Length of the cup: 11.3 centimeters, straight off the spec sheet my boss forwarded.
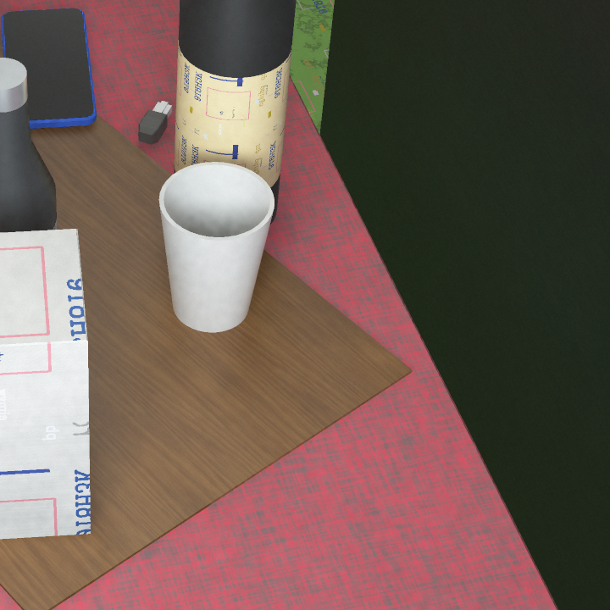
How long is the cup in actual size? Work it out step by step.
True span = 11.3 cm, as given
No estimate is needed, so the answer is 11.3 cm.
